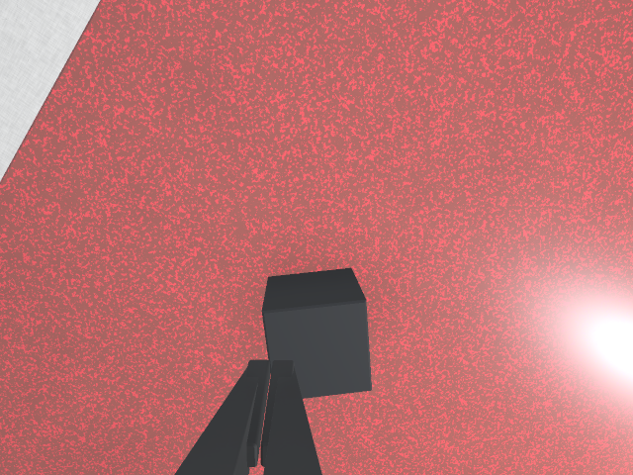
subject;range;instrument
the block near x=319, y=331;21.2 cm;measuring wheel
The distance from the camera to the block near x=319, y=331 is 21.2 cm.
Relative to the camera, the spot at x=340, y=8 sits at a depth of 22.6 cm.
